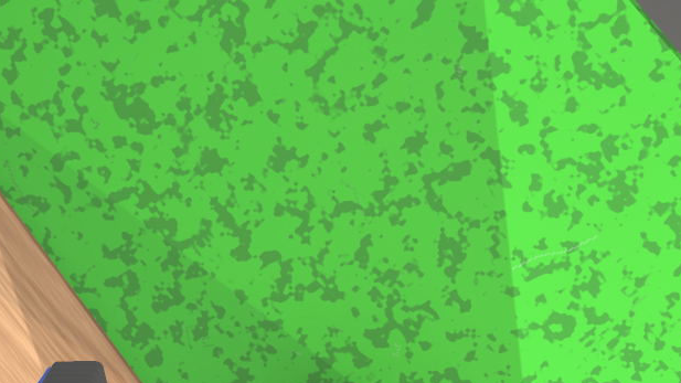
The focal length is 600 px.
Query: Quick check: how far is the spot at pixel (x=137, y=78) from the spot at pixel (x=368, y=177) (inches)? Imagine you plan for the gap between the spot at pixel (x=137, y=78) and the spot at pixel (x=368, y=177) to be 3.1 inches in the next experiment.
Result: around 2.7 inches
